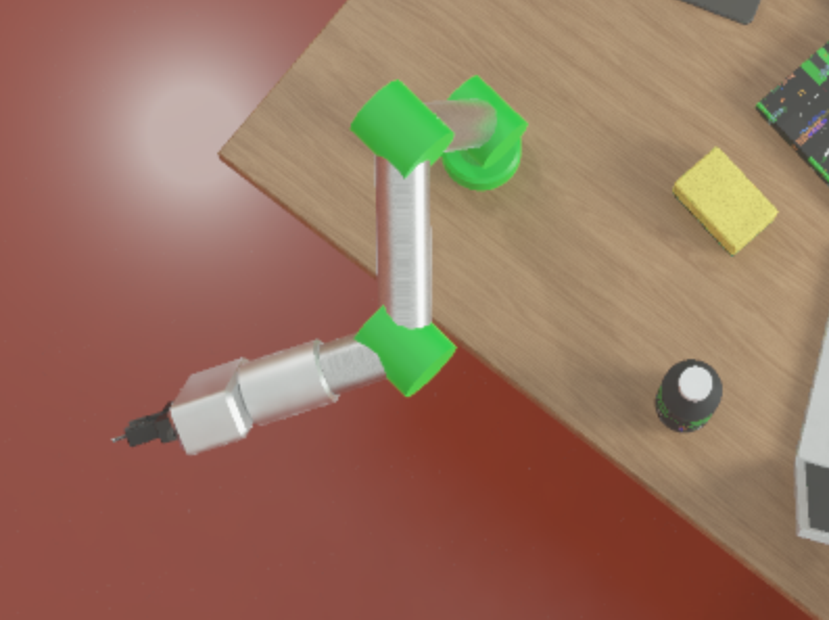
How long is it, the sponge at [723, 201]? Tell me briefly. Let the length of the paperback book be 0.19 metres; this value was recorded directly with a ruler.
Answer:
Along its longest axis, the sponge at [723, 201] measures 0.09 metres.
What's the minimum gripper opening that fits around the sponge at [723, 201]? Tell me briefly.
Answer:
For the sponge at [723, 201], the width is 0.06 metres.
